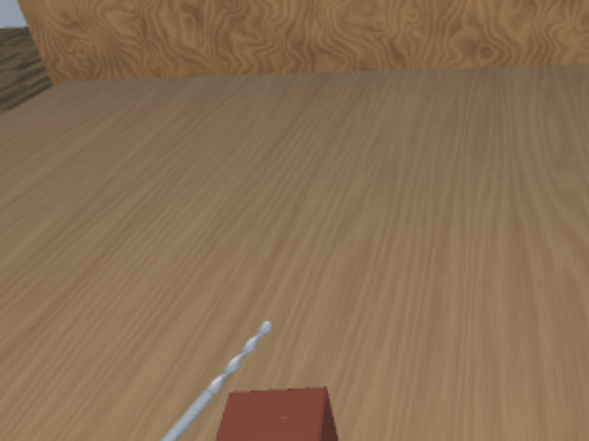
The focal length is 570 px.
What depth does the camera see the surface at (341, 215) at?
28.7 cm.
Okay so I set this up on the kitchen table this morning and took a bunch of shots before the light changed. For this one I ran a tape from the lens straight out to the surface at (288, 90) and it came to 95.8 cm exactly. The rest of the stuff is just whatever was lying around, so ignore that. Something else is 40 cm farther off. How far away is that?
135.8 cm.
